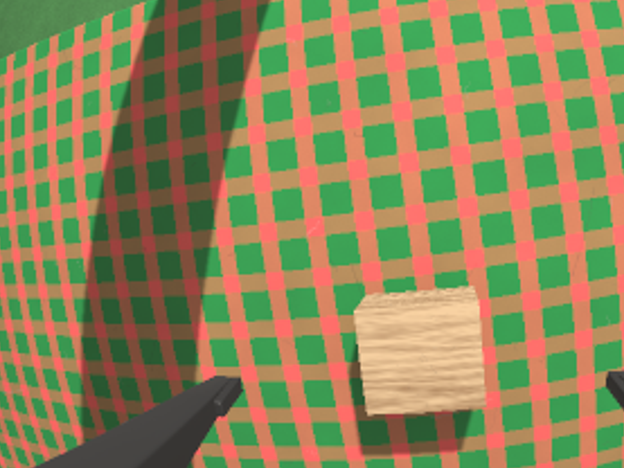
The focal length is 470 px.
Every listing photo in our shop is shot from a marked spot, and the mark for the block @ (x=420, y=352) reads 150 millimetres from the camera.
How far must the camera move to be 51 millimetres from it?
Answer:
99 millimetres
